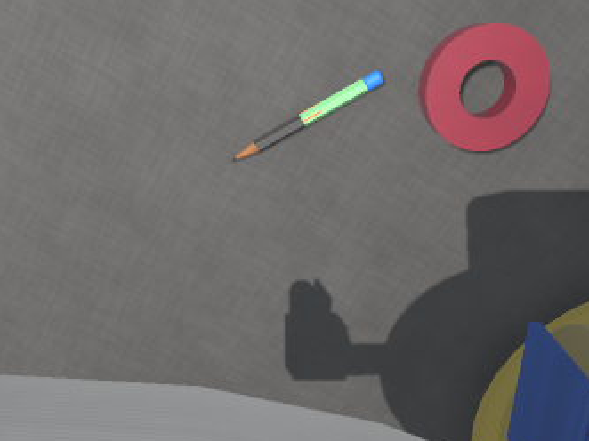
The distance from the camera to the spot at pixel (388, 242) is 384 mm.
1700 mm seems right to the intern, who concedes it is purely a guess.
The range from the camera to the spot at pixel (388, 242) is 384 mm.
